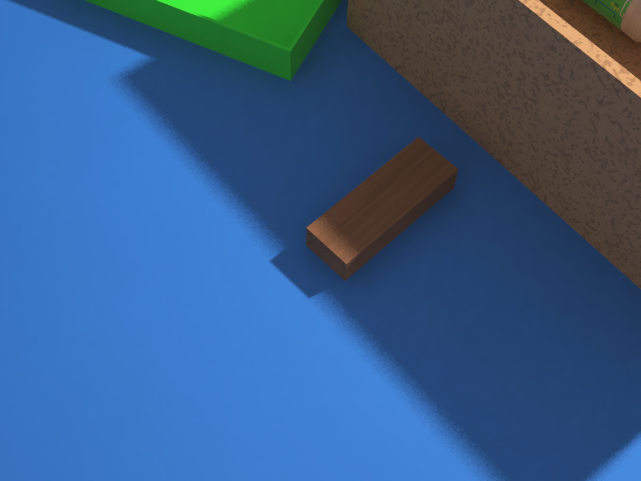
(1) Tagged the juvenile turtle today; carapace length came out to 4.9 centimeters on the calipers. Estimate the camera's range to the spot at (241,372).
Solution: The camera is 50.2 centimeters from the spot at (241,372).
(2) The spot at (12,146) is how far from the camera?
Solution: I'd say 57 centimeters.
